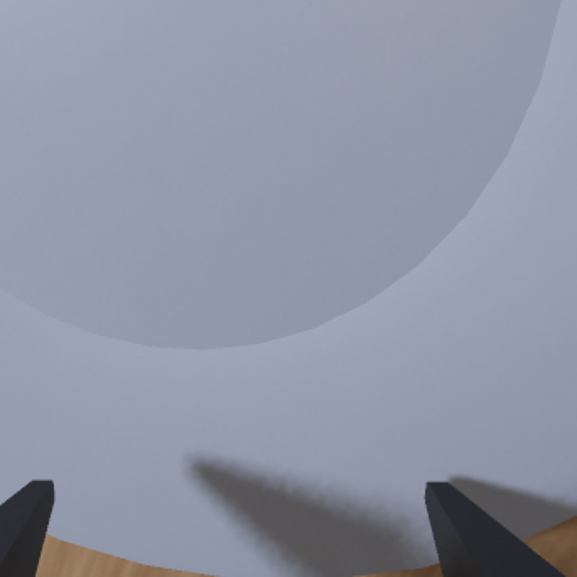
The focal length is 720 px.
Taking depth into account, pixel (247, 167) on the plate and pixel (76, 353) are 57 millimeters apart.
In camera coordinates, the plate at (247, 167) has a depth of 128 millimeters.
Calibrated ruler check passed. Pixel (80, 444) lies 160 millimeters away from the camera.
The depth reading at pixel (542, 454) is 132 millimeters.
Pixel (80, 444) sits 160 millimeters from the camera.
